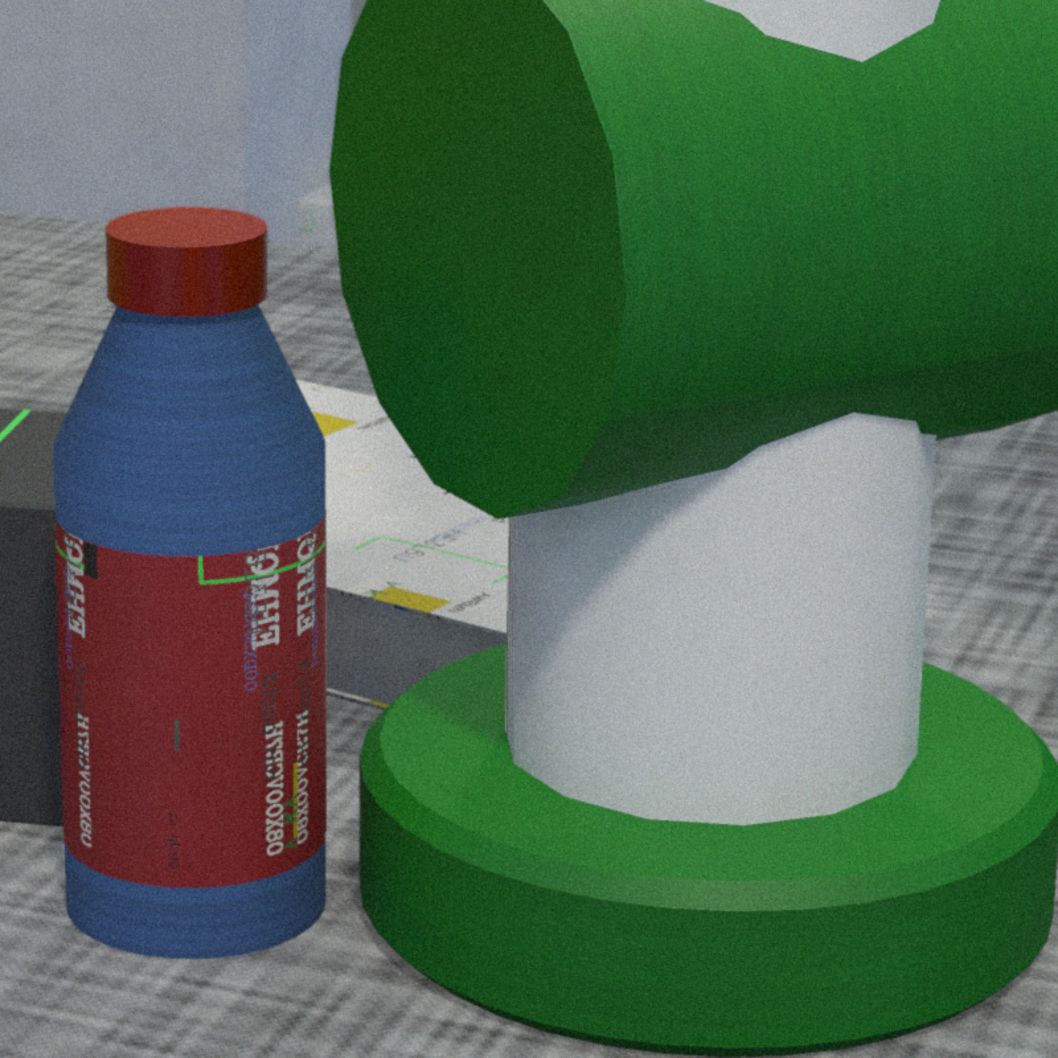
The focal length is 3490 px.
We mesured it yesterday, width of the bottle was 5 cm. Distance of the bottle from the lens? 63.8 cm.
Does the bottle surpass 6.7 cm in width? nope
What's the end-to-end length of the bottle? It's 14.1 cm long.
